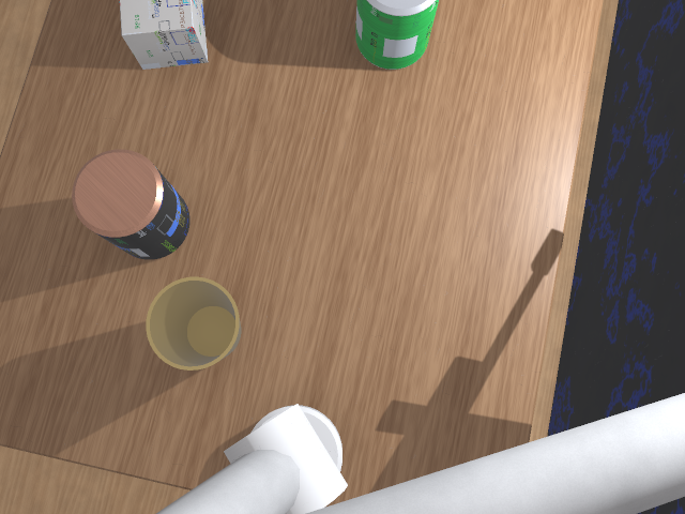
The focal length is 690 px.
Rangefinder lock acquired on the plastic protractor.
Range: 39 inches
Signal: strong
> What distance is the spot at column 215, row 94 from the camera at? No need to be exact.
Maybe 27 inches.
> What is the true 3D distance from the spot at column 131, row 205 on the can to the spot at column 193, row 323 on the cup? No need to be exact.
Straight line: 6 inches.
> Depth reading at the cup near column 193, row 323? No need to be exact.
Depth: 25 inches.
